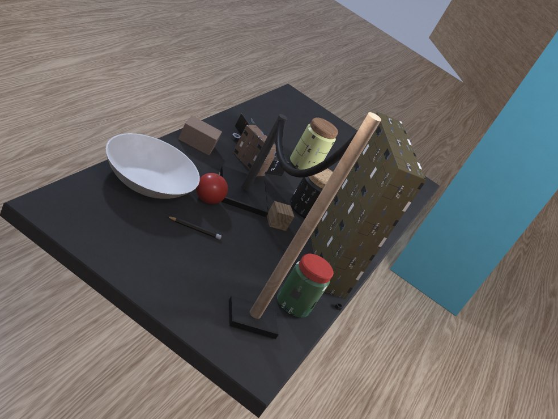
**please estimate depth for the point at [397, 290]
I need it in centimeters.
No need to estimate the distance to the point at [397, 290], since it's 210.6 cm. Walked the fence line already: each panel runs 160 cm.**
210.6 cm

